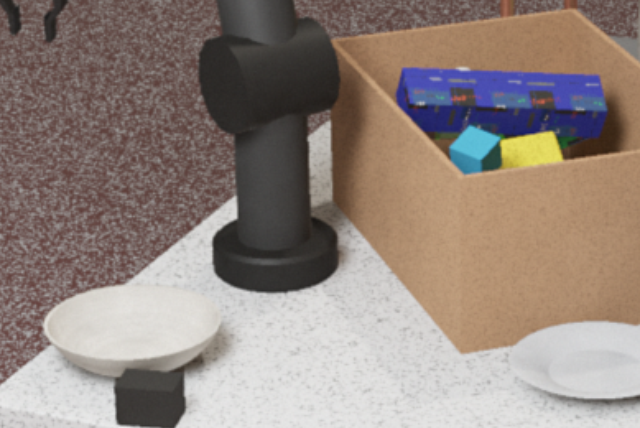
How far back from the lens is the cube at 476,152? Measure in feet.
8.9
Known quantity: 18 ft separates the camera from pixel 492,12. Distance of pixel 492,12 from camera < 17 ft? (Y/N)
N
